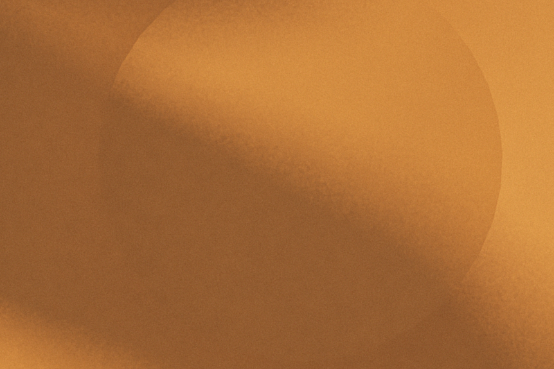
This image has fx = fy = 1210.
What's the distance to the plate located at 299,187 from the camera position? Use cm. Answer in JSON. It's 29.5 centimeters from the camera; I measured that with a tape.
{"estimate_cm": 29.5}
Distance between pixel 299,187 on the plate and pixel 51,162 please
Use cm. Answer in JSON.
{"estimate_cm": 6}
